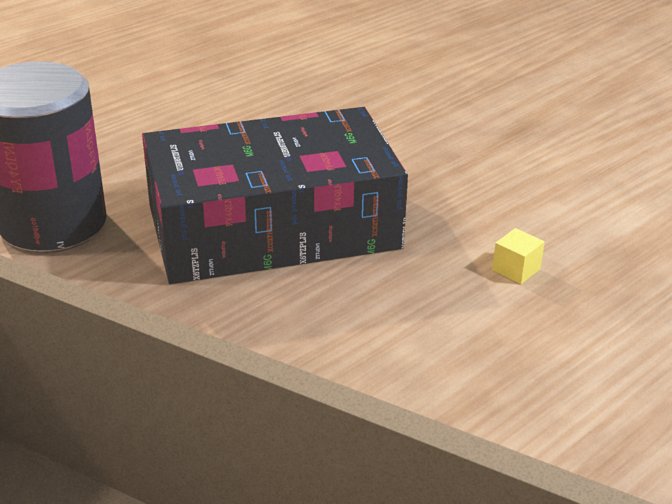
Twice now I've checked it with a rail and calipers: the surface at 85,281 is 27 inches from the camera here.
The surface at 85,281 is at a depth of 27 inches.
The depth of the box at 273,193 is 26 inches.
